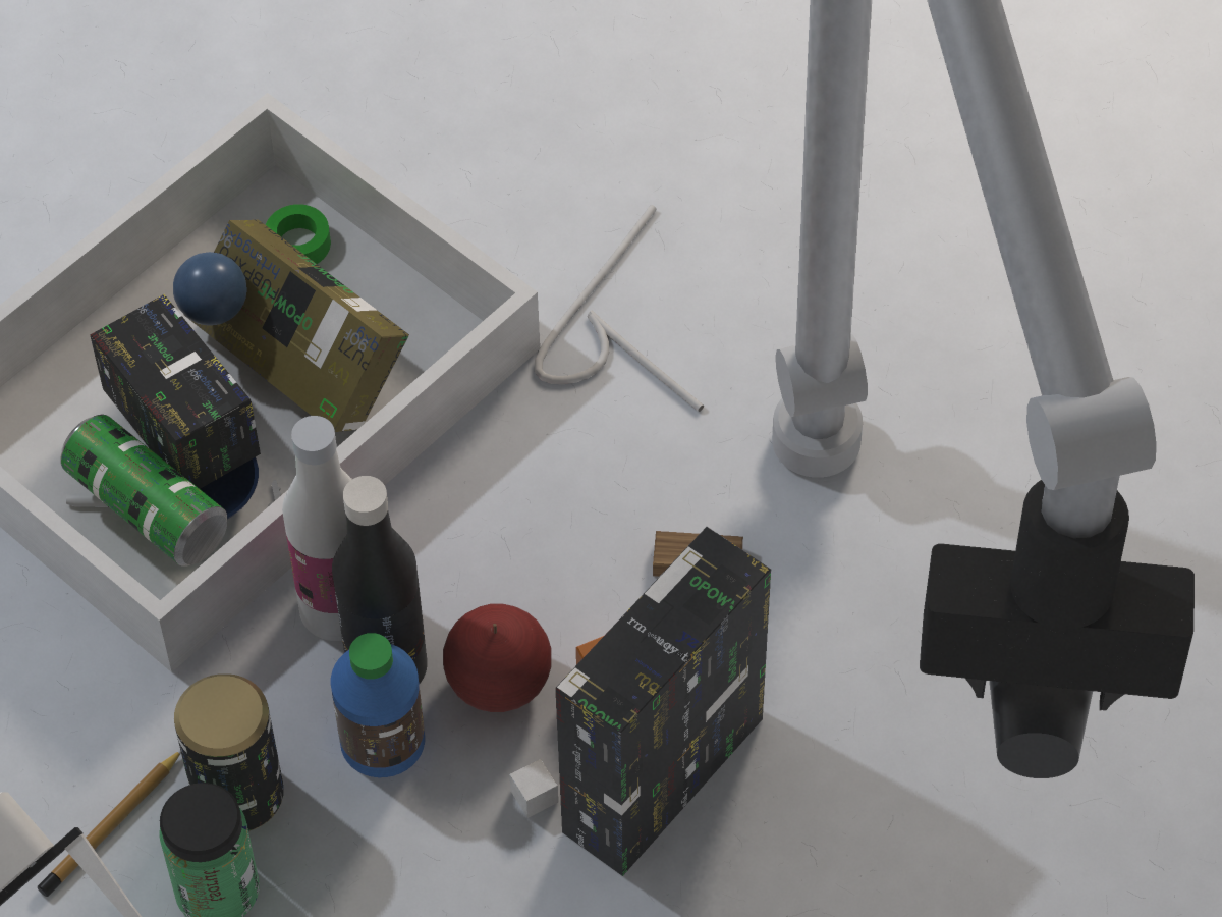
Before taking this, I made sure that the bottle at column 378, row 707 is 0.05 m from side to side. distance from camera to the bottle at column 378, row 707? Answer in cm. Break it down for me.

Actual size ≈ 5.0 cm, as given
Edges: (335, 710), (420, 699)
Size in the image = √((420 − 335)² + (710 − 699)²) = 86 px
Focal length ≈ 3300 px
Depth = focal length × actual size ÷ size in the image = 3300 × 5.0 ÷ 86 = 191.9 cm
